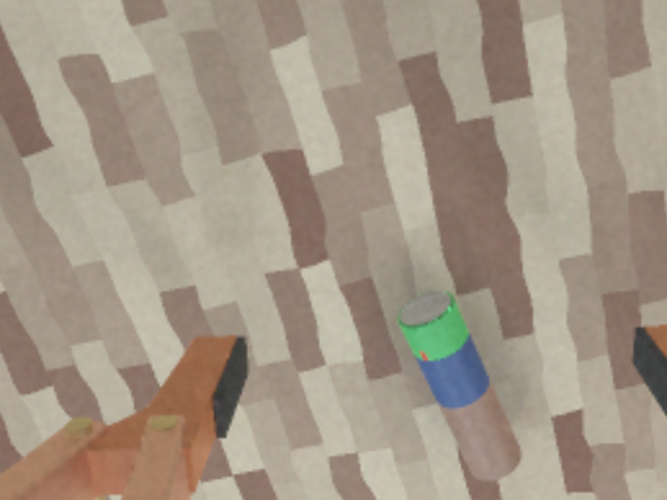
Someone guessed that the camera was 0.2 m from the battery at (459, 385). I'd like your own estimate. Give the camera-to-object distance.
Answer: about 0.18 m
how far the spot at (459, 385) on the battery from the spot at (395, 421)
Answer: about 0.03 m
